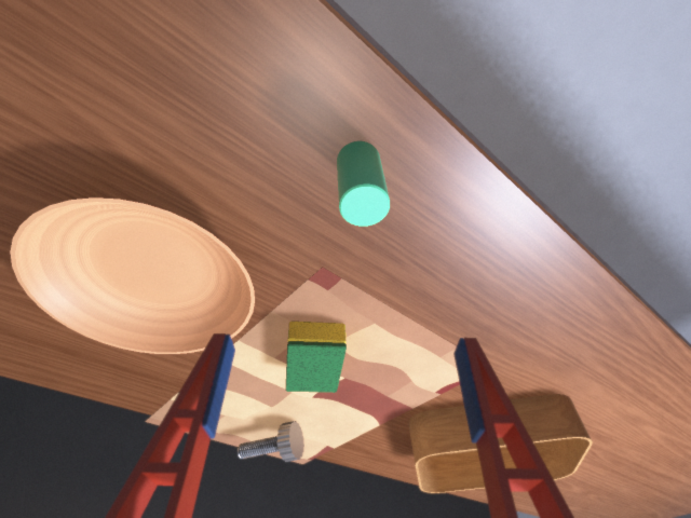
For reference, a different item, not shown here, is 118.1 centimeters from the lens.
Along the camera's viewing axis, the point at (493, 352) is 44.2 centimeters out.
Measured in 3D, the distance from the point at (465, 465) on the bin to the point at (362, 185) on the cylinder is 57.1 centimeters.
